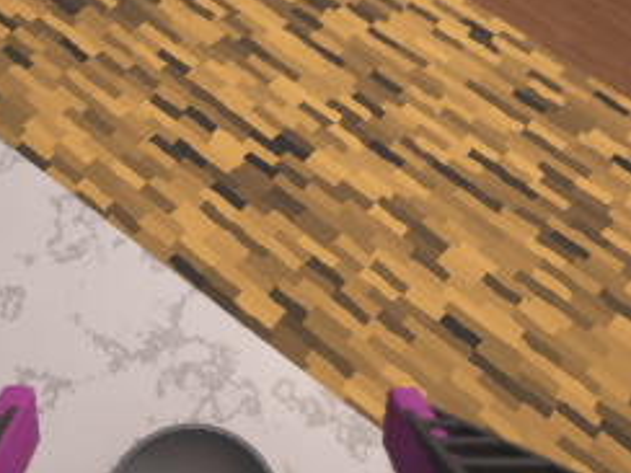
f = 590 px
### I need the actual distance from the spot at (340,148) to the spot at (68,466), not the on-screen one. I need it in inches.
About 10.5 inches apart.

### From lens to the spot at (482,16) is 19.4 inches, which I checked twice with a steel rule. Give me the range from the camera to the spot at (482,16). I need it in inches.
That's 19.4 inches.

